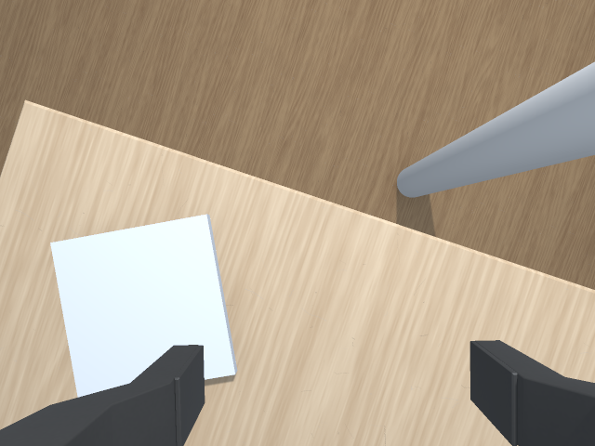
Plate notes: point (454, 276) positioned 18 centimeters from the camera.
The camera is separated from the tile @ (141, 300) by 18 centimeters.
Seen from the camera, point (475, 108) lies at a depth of 84 centimeters.
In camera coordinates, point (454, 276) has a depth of 18 centimeters.
